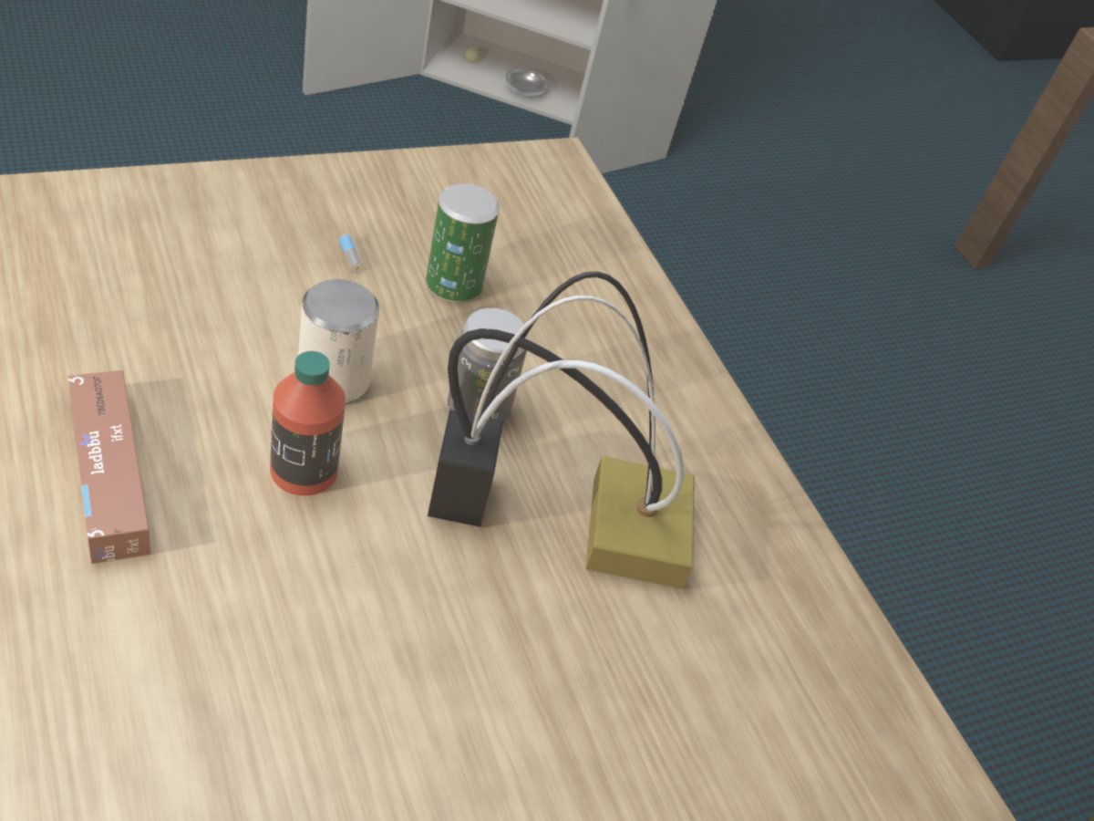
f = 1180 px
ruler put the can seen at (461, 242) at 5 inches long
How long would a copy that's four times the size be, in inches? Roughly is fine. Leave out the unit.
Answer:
20
